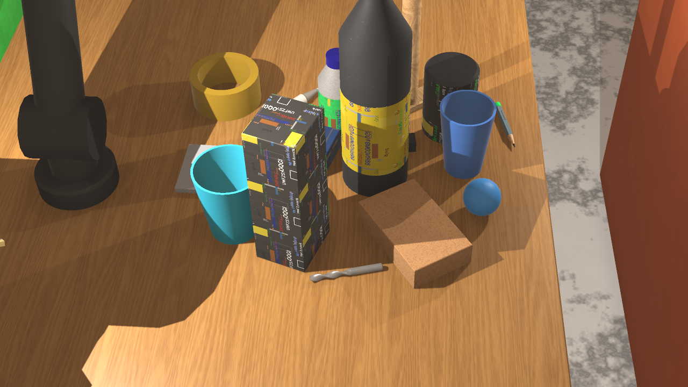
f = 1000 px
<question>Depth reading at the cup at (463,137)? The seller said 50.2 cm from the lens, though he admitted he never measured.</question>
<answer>127.5 cm</answer>
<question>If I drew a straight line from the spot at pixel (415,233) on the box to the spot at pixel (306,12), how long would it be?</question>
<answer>53.7 cm</answer>
